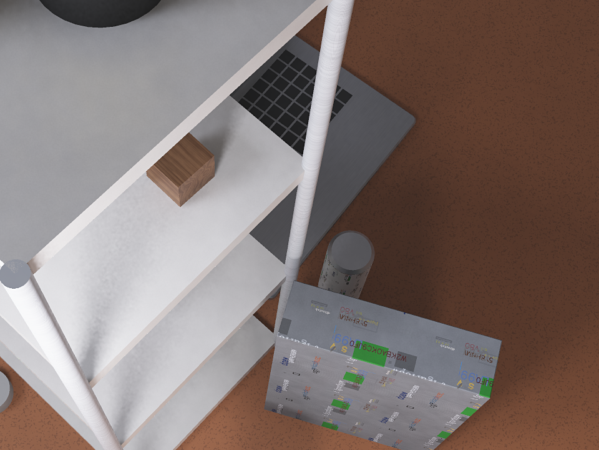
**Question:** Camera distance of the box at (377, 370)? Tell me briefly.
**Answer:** Approximately 0.927 meters.

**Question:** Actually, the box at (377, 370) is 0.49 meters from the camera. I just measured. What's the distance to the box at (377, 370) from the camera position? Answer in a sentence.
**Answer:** The answer is 0.49 meters.

